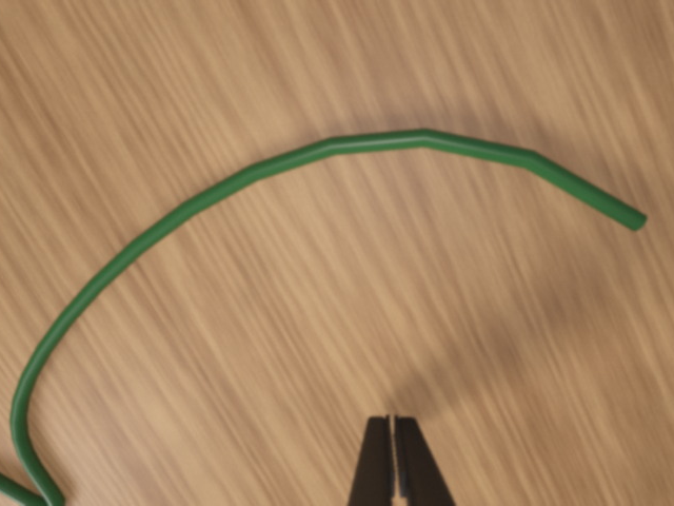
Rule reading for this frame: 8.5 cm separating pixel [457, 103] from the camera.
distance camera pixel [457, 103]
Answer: 8.5 cm.
